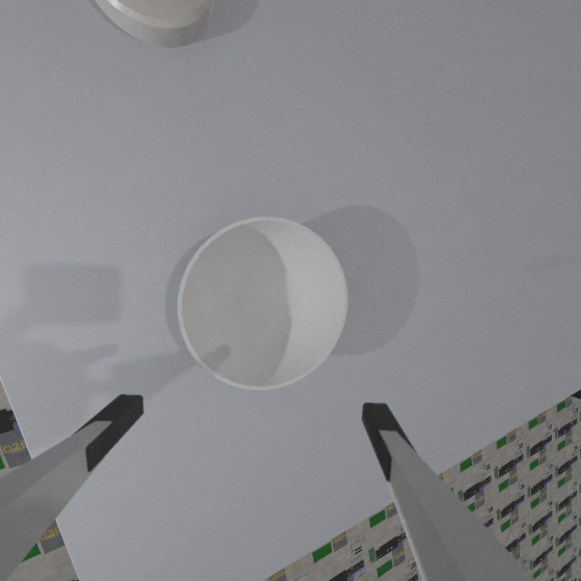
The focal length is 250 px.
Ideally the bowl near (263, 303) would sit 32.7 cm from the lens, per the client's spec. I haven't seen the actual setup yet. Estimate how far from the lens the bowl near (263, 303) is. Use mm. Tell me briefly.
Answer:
Its depth is about 237 mm.
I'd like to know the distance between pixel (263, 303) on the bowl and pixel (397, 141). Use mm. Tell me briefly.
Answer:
The distance is about 234 mm.
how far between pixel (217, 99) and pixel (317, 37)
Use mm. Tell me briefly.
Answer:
120 mm
